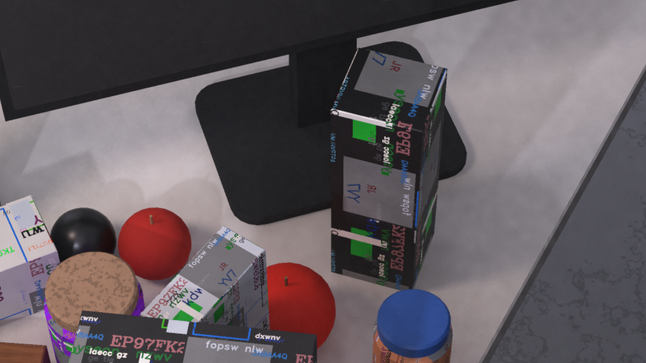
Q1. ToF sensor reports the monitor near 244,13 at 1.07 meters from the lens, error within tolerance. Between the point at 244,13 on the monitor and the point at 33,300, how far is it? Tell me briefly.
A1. 0.23 meters

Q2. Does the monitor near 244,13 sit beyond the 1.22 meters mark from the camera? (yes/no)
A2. no

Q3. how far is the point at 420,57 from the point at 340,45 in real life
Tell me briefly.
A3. Straight line: 0.11 meters.

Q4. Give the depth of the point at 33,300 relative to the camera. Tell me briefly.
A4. Depth: 1.09 meters.

